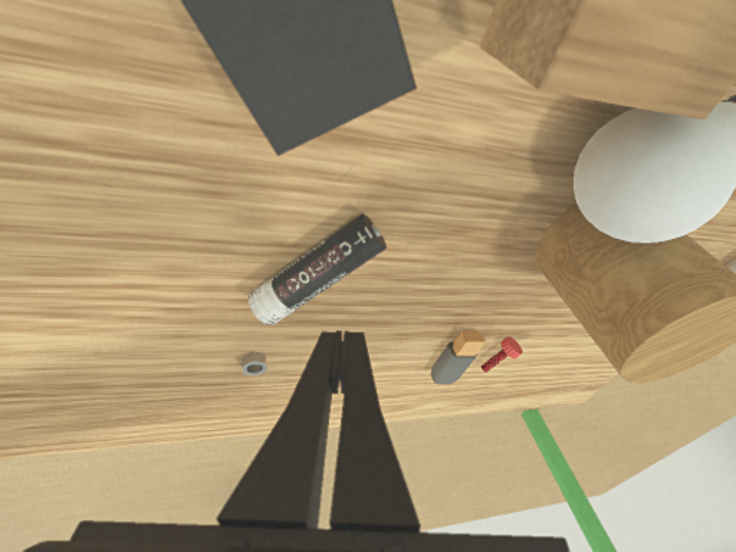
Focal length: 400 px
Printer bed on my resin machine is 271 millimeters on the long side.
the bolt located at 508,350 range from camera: 266 millimeters.
